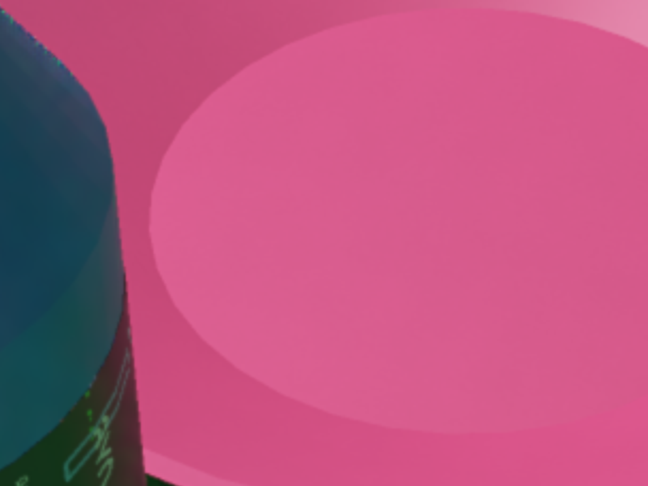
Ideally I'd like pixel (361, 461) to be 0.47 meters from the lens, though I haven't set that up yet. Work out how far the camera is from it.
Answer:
0.36 meters or so.
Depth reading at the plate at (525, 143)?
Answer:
It's about 0.41 meters away.
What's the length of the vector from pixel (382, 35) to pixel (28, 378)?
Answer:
They're about 0.17 meters apart.
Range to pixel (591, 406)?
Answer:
0.38 meters from the camera.
